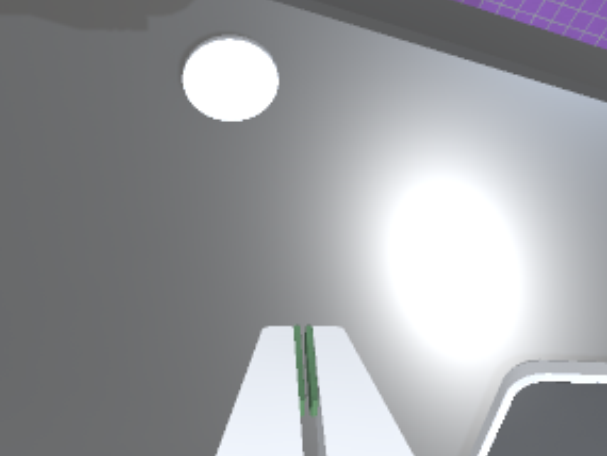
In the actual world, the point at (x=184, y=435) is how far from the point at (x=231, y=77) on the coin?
My estimate is 151mm.
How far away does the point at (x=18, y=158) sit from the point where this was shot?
190mm.
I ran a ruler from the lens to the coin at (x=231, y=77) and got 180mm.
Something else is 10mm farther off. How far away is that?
It works out to 190mm.
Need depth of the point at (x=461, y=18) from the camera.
The camera is 195mm from the point at (x=461, y=18).
